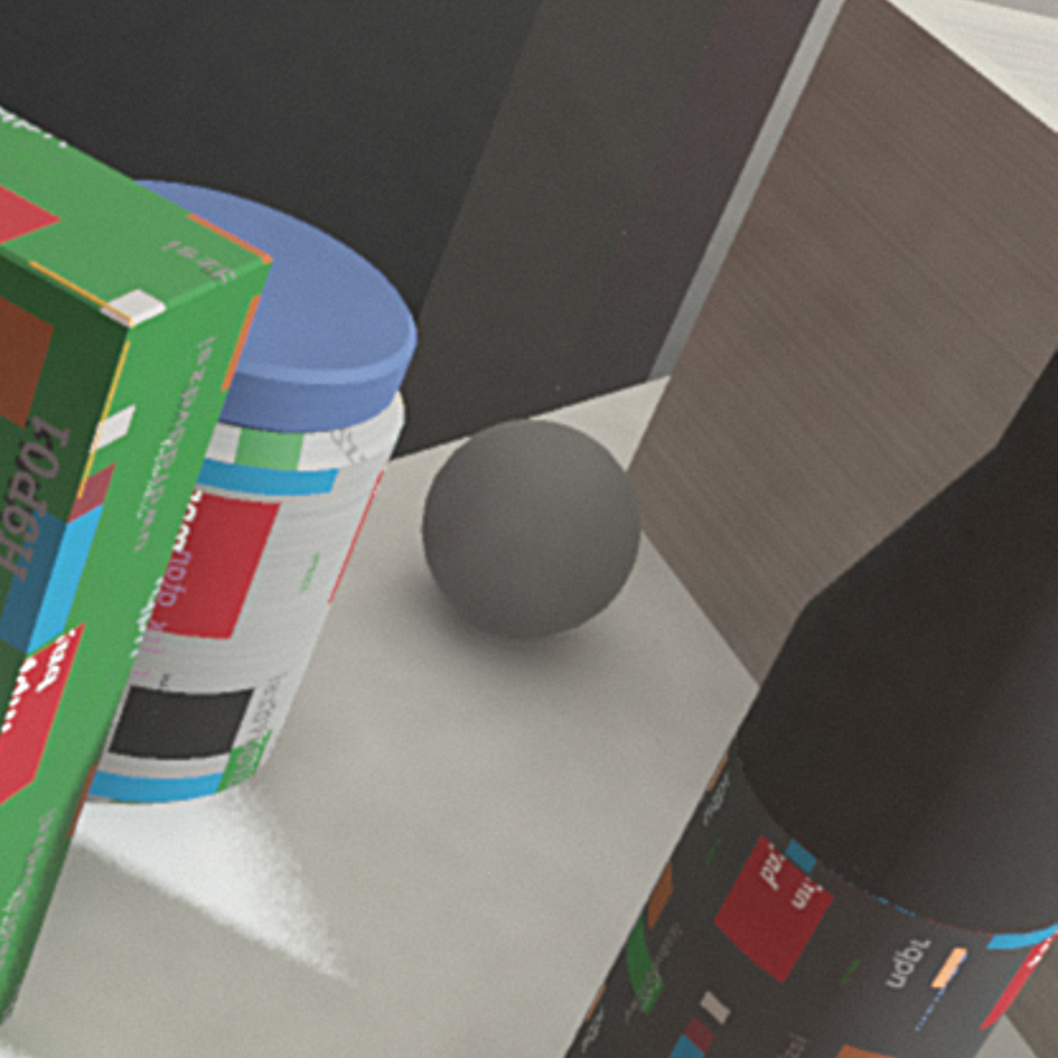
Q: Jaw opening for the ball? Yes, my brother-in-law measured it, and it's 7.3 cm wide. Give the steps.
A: Real size = 7.3 cm (your figure)
Answer: 7.3 cm
